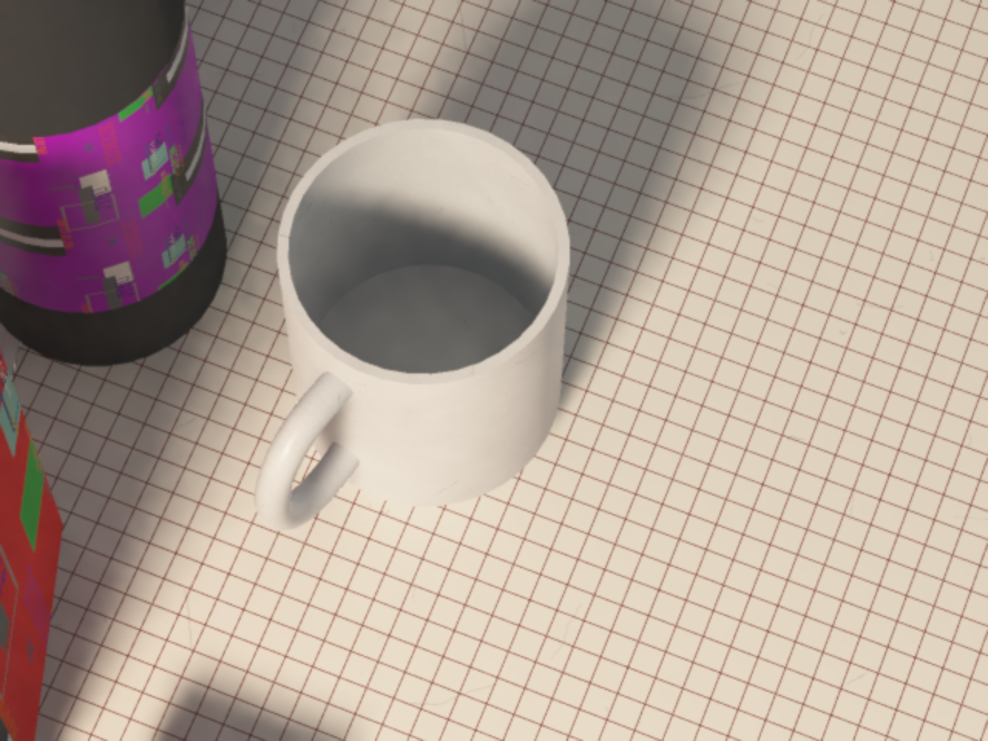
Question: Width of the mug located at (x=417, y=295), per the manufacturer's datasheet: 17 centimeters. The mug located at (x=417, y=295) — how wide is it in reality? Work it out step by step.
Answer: Physical size ~ 17.0 cm (from the question)
Answer: 17.0 cm
